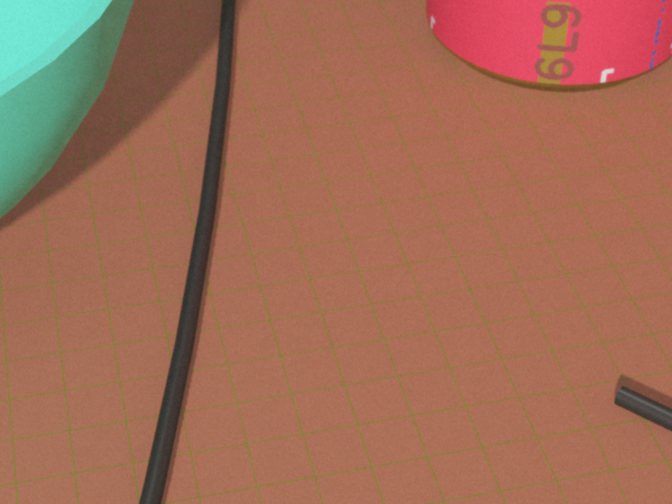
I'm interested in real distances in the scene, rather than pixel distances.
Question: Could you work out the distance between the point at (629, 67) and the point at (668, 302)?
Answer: 7.5 cm

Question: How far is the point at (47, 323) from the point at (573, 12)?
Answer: 13.9 cm

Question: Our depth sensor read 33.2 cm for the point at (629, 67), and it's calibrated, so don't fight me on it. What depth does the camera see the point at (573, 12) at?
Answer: 31.9 cm

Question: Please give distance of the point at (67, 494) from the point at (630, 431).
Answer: 10.3 cm

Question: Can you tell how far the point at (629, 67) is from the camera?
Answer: 33.2 cm

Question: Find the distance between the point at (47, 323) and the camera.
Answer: 27.6 cm

